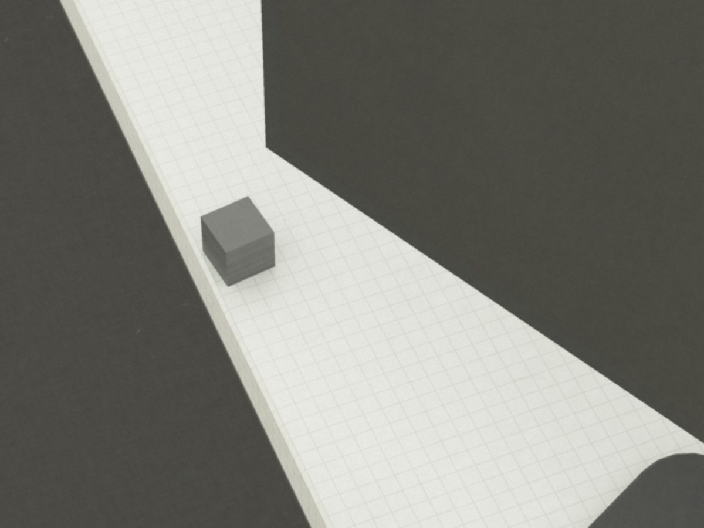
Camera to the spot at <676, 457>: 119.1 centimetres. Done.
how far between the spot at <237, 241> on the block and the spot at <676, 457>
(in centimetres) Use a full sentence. The 3D distance between the spot at <237, 241> on the block and the spot at <676, 457> comes to 25.5 centimetres.
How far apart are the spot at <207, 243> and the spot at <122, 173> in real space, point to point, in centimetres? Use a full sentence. A straight line from the spot at <207, 243> to the spot at <122, 173> would be 119.5 centimetres long.
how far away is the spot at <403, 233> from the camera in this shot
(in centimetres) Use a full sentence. The camera sees the spot at <403, 233> at a depth of 105.6 centimetres.
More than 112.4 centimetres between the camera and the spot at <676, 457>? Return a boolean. True
